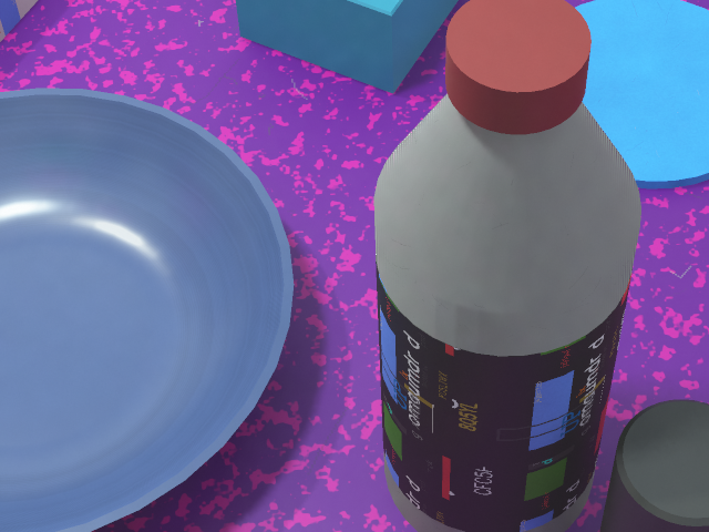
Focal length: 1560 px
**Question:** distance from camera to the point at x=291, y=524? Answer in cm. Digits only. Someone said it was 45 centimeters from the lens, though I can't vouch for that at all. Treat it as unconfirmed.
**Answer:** 45.7

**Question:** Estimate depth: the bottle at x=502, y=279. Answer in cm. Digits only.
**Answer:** 34.4

